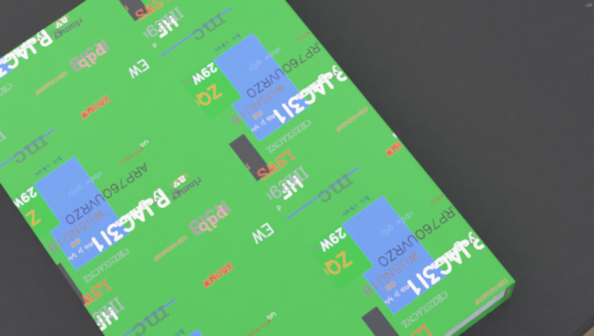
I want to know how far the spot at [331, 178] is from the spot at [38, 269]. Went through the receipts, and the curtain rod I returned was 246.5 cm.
About 14.4 cm.
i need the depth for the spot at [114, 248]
About 57.9 cm.
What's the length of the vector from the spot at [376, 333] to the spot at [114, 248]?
About 12.1 cm.
